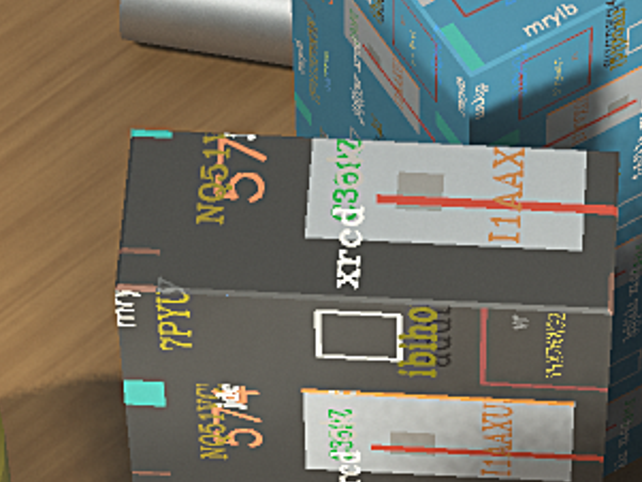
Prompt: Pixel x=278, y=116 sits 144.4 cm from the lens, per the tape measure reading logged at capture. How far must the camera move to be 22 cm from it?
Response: 122.4 cm

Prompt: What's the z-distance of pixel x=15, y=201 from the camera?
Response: approx. 143 cm

